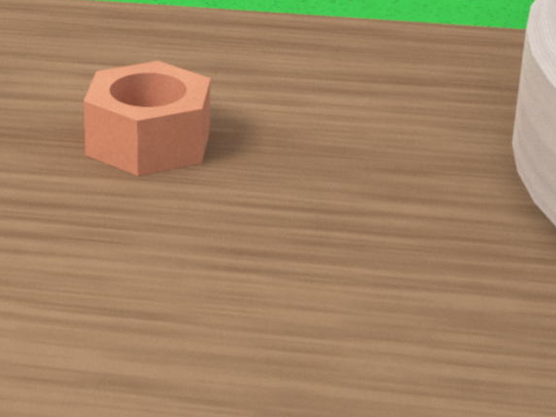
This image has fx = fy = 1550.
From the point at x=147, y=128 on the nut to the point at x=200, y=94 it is 1.6 cm.
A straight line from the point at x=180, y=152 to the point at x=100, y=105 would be 2 cm long.
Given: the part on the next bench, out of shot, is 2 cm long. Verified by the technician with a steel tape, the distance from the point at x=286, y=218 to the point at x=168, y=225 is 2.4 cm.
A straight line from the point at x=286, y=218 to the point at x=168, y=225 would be 2.4 cm long.
